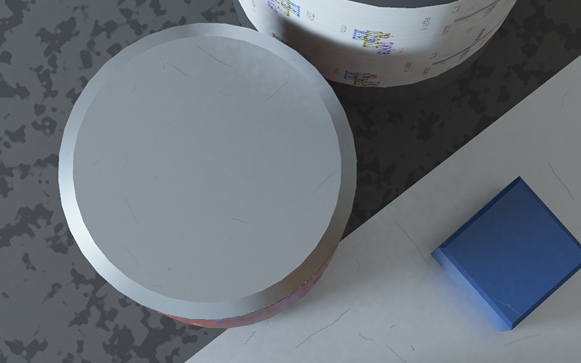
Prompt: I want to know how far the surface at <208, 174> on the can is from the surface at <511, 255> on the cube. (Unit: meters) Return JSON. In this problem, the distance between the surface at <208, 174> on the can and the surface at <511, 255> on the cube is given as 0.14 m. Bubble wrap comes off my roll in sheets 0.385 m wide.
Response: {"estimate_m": 0.14}

